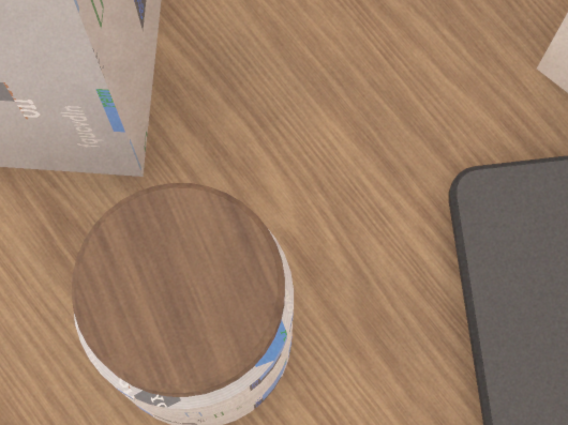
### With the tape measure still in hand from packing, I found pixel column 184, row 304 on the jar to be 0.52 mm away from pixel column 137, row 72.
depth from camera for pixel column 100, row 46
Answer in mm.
331 mm

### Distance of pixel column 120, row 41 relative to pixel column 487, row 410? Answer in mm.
168 mm

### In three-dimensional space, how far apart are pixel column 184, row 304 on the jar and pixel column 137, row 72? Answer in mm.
0.52 mm can't be right. It looks like about 104 mm.

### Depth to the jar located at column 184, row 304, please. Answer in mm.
330 mm

